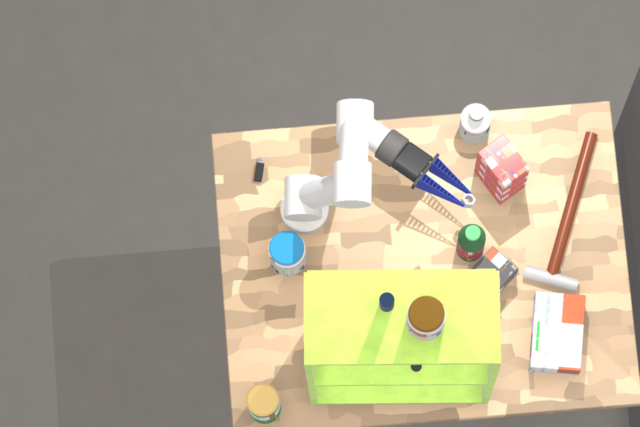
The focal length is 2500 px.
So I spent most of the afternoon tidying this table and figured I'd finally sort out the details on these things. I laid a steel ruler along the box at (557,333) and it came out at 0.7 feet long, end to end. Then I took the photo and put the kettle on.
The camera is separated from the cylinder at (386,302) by 19.3 feet.
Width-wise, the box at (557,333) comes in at 0.4 feet.
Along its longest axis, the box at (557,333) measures 0.7 feet.
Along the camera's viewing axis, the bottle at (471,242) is 21.4 feet out.
